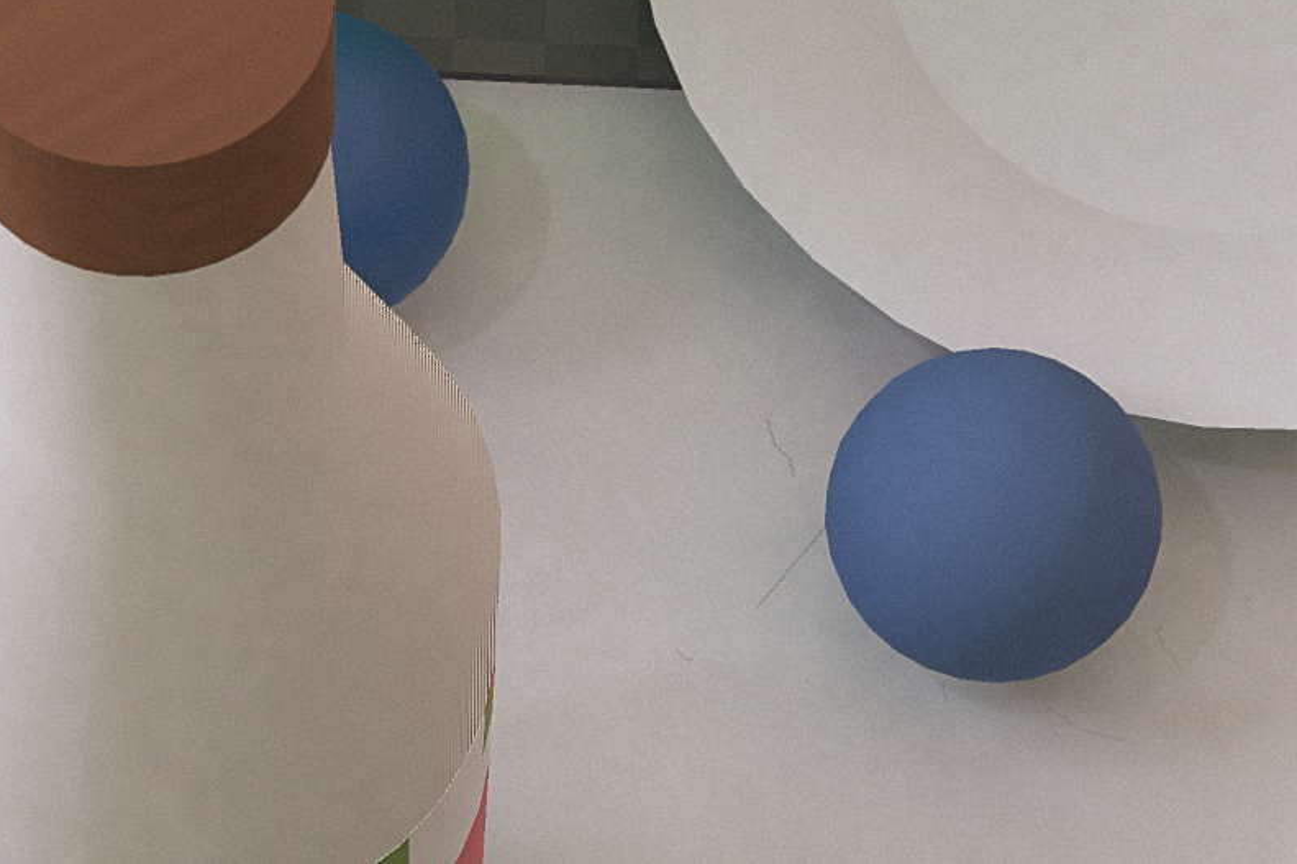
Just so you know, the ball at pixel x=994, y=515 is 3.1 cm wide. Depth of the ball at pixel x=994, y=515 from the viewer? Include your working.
True span ≈ 3.1 cm (given)
Endpoints: (833, 467), (1152, 562)
Apparent span = √((1152 - 833)² + (562 - 467)²) = 333 px
Focal length ≈ 4790 px
Distance from the camera = focal length · true span / apparent span = 4790 · 3.1 / 333 = 44.6 cm
